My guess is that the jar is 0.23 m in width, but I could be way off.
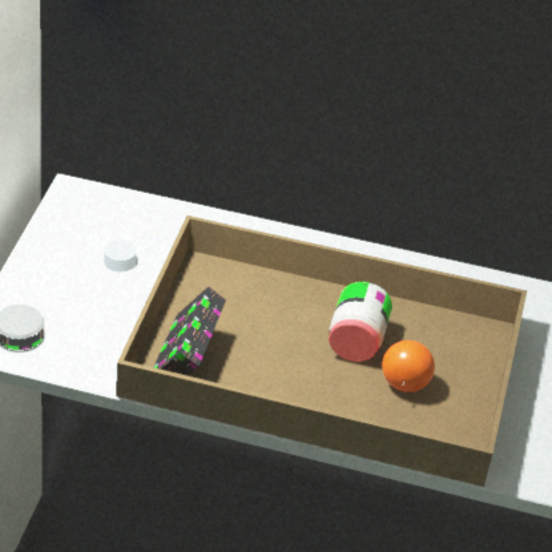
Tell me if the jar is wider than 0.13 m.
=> no
